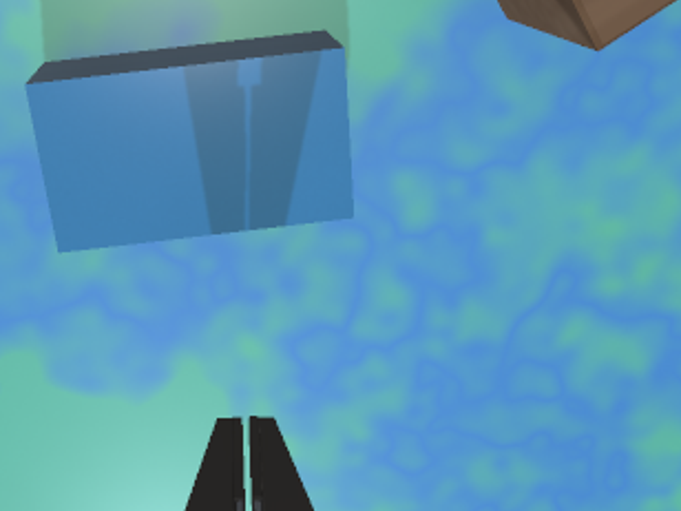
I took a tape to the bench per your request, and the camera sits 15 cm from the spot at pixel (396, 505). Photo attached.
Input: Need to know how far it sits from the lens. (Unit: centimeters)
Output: 15 cm
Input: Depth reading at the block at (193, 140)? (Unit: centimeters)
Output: ~10.3 cm
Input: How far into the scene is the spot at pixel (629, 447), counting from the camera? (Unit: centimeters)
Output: ~15.3 cm
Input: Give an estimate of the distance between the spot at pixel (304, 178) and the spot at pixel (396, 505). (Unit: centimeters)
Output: ~6.9 cm
